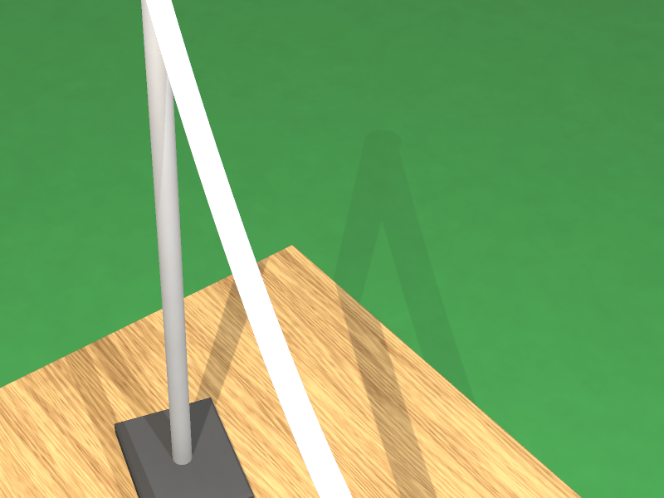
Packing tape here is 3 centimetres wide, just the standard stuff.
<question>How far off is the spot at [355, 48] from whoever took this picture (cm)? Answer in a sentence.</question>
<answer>It's about 285.7 centimetres away.</answer>
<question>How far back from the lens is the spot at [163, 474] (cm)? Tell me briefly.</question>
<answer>Approximately 91.5 centimetres.</answer>
